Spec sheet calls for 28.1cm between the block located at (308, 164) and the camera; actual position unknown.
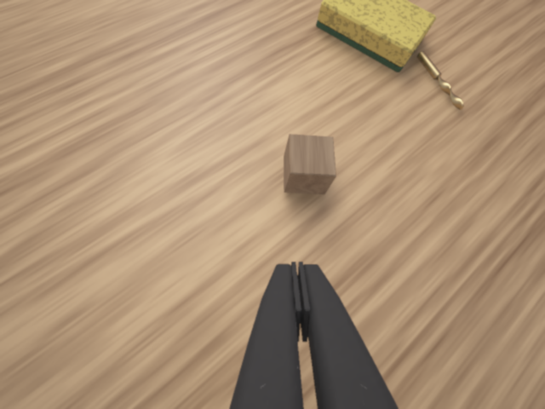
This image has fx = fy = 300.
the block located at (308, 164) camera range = 20.8cm
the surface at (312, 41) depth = 30cm
